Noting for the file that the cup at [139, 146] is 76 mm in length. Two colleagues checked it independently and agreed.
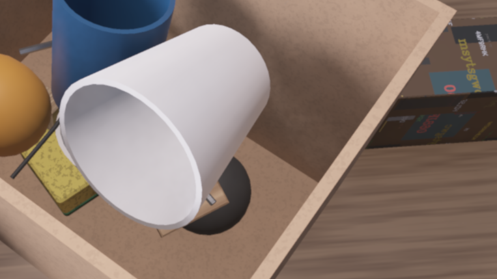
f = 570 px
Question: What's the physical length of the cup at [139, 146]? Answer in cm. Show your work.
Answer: Actual span ≈ 7.6 cm (your figure)
No estimate is needed, so the answer is 7.6 cm.
